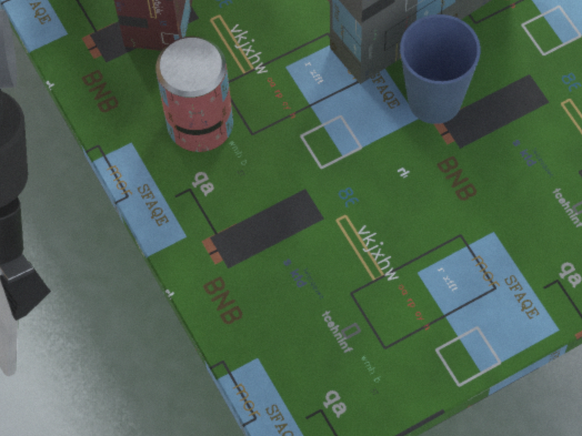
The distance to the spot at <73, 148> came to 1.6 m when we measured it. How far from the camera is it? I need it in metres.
1.6
